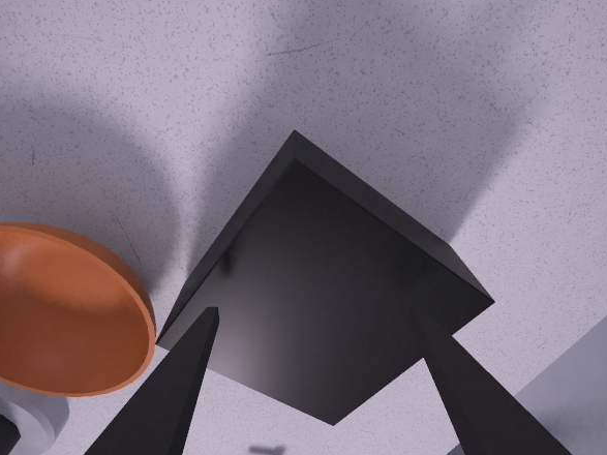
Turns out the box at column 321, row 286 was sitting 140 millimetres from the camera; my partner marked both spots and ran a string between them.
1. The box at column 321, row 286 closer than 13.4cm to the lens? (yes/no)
no
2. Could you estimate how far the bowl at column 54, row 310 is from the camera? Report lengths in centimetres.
20.2cm.
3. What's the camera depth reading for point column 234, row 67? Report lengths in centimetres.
Depth: 14.4cm.
